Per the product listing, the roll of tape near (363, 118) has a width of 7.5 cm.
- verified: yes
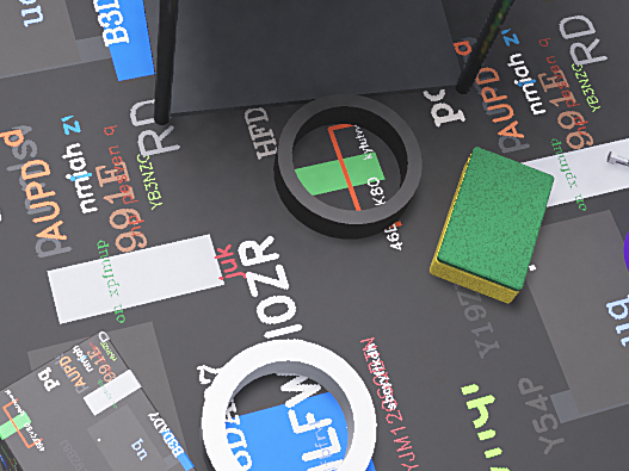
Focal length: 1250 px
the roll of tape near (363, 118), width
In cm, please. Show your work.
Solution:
Real size = 7.5 cm (as stated)
So the width is 7.5 cm.
